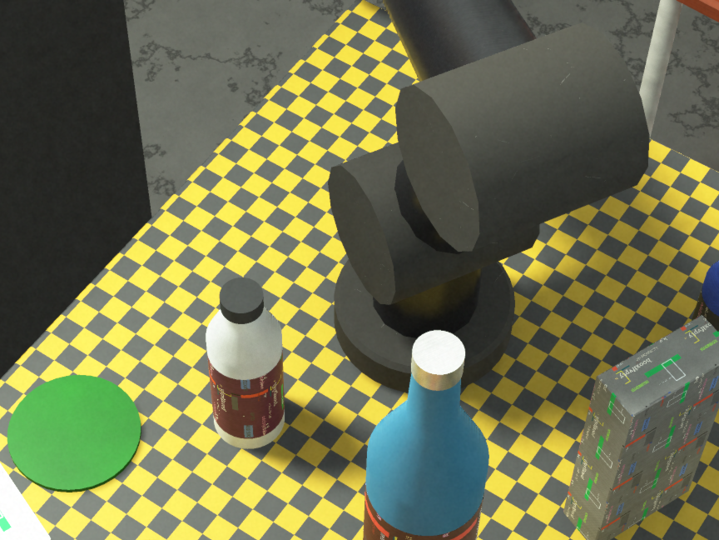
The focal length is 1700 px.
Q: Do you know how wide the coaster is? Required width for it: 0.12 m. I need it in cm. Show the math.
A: Distance from the camera ~ 127.6 cm
Edges: (7, 433), (141, 433)
Size in pixels = 141 - 7 = 134 px
Real size = distance from the camera * size in pixels / focal length = 127.6 * 134 / 1700 = 10.1 cm
